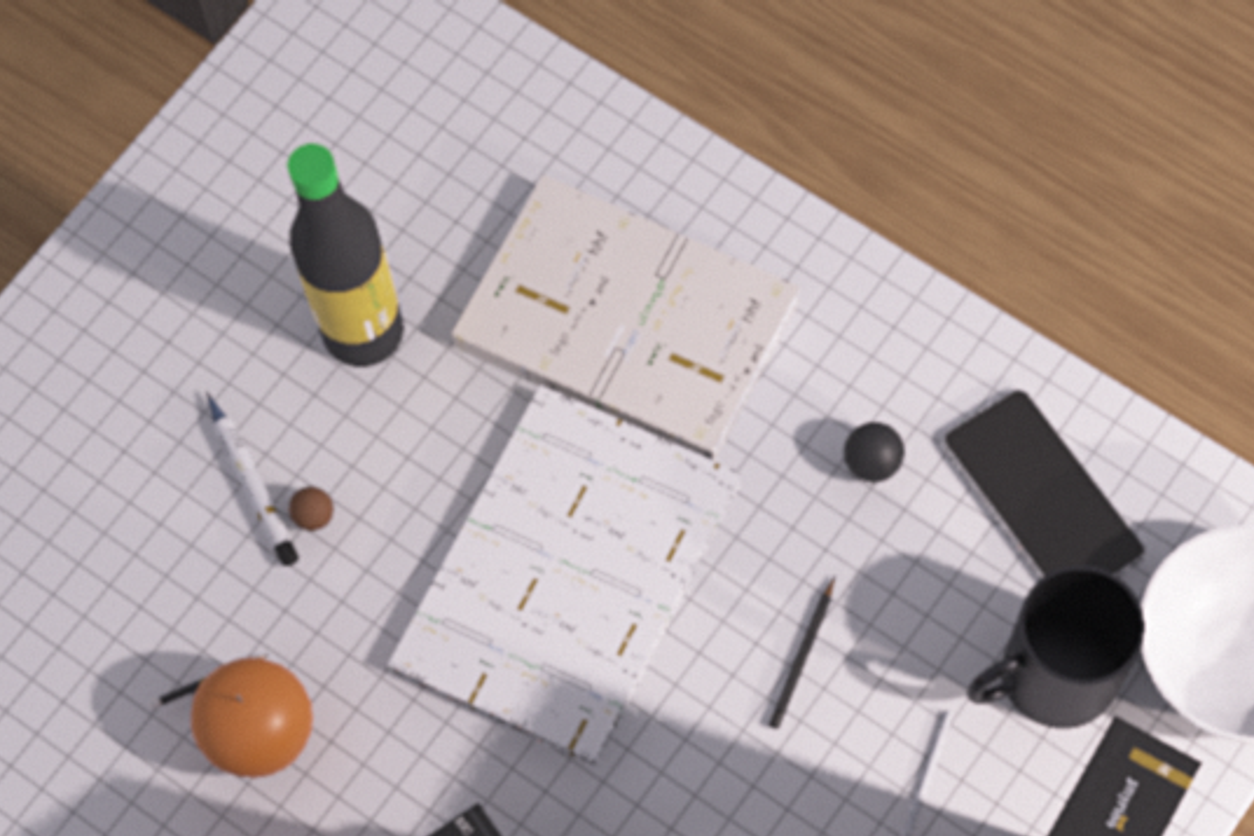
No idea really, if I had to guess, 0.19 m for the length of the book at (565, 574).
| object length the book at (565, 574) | 0.23 m |
